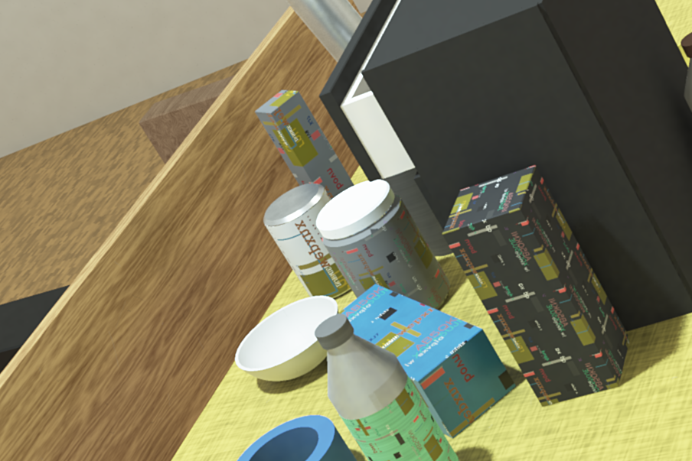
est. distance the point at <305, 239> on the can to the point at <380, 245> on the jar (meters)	0.17
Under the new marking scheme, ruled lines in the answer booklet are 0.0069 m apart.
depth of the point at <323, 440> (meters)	1.61
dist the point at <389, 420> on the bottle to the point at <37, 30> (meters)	4.5
